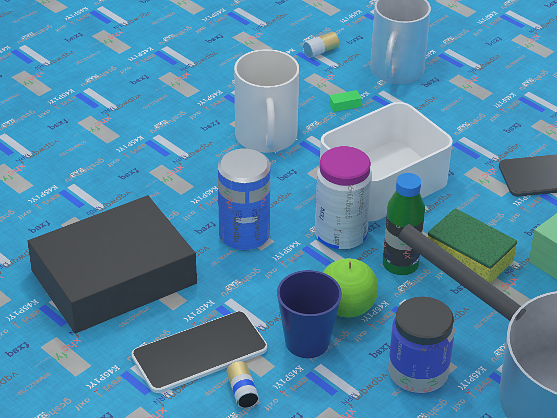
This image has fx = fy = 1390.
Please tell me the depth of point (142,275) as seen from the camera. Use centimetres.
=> 169
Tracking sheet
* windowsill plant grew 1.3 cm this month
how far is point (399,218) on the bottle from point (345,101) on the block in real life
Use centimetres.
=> 35
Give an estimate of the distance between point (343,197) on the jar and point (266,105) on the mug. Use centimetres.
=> 22
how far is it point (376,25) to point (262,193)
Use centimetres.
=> 42
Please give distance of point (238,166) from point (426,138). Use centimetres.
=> 31
